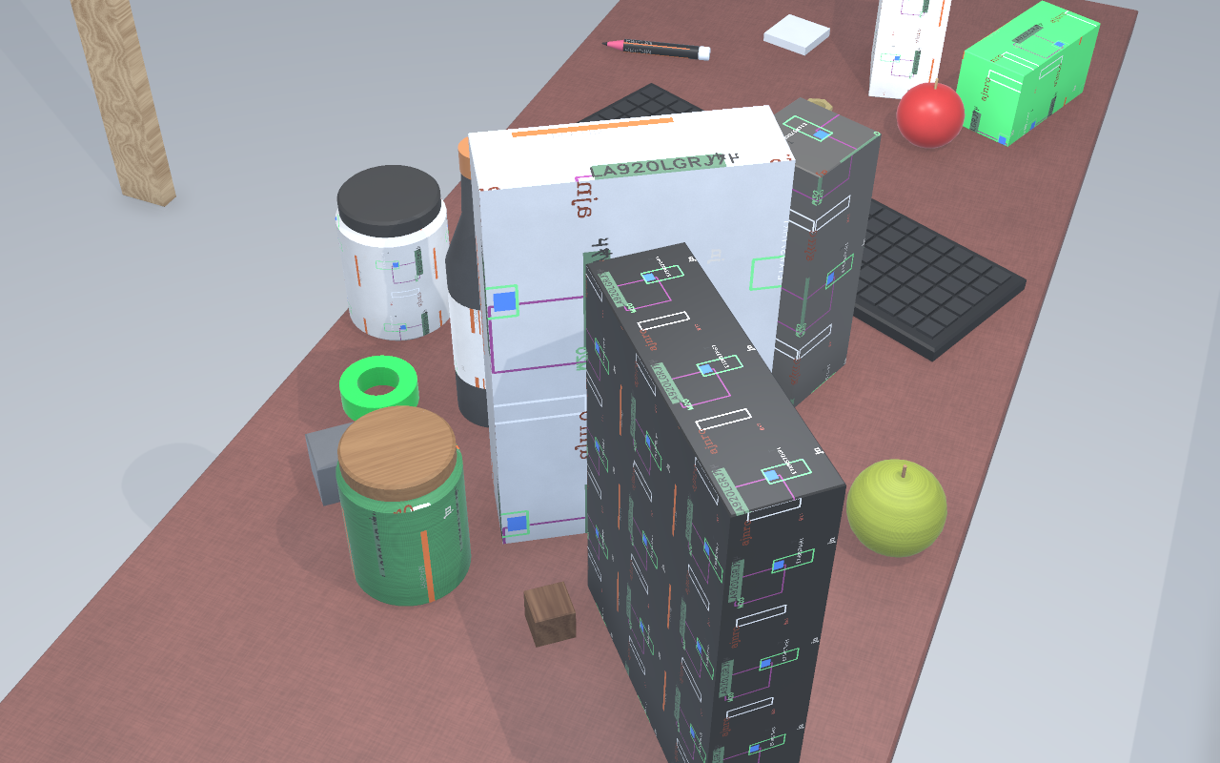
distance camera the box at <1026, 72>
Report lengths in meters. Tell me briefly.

1.321 m from the camera.

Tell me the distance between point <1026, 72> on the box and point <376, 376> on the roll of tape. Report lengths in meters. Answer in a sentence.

It comes to 0.659 m.

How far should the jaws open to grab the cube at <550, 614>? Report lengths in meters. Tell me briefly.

Around 0.031 m across.

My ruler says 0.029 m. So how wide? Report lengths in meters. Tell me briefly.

According to the information above, 0.029 m.

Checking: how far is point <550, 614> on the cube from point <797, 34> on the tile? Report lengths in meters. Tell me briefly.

Straight line: 0.752 m.

